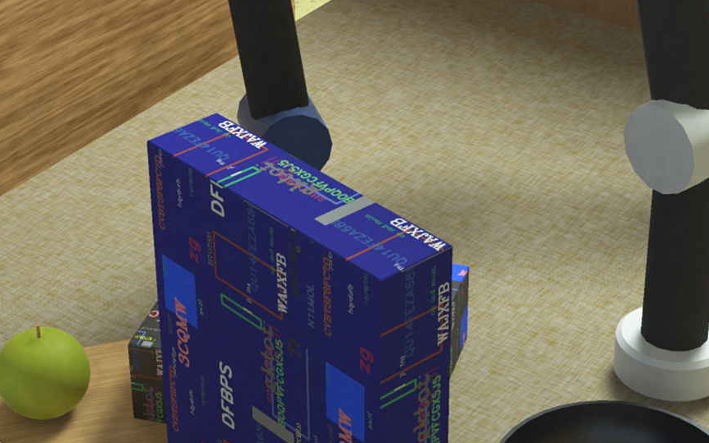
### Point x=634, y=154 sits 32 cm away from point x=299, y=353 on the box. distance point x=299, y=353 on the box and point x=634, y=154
32 cm

